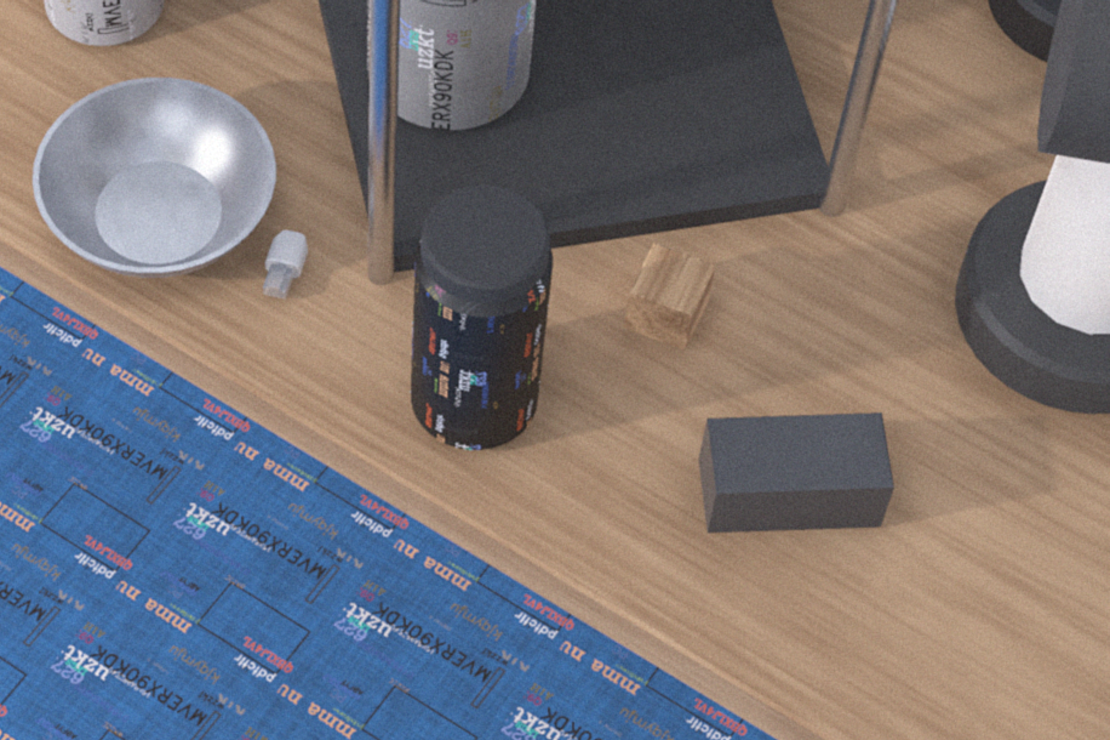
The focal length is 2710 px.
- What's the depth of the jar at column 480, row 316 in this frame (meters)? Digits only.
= 1.21
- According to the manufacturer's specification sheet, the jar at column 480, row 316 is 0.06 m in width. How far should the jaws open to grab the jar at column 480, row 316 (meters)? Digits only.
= 0.06
